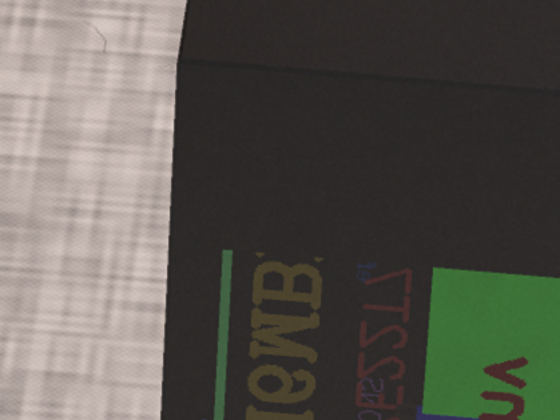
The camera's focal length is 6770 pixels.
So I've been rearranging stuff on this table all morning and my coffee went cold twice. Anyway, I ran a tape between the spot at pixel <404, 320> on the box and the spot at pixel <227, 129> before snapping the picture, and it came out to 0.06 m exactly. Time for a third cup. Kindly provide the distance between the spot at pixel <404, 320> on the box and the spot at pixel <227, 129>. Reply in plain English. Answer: Measured in 3D, the distance from the spot at pixel <404, 320> on the box to the spot at pixel <227, 129> is 0.06 m.
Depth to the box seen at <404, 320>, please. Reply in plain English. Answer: The camera sees the box seen at <404, 320> at a depth of 1.42 m.
